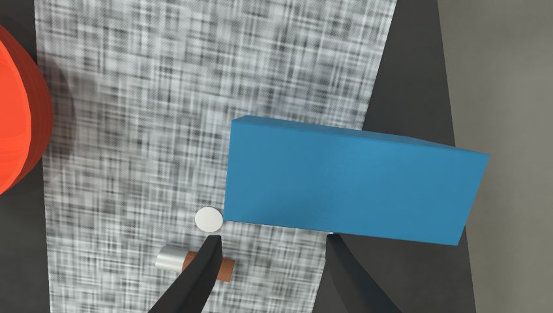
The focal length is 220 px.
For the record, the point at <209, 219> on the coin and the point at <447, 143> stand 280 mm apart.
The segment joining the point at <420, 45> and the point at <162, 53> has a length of 255 mm.
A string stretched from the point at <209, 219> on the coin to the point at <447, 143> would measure 280 mm.
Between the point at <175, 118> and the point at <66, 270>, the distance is 234 mm.
